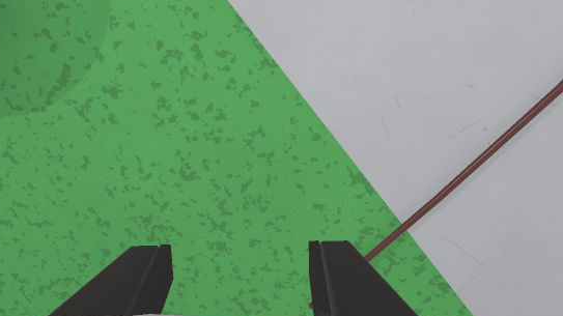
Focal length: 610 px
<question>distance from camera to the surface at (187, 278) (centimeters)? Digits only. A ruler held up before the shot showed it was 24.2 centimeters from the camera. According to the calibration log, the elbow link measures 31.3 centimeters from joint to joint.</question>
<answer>24.2</answer>
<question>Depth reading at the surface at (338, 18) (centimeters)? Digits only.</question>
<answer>17.8</answer>
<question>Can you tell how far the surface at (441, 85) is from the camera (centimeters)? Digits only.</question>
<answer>18.5</answer>
